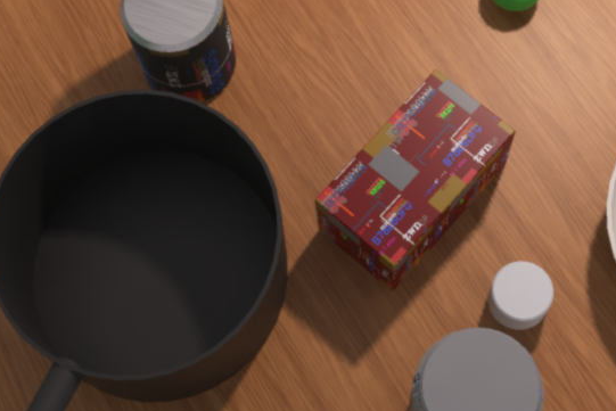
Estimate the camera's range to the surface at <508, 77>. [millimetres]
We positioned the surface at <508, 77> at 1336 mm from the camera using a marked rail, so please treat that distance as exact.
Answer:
1336
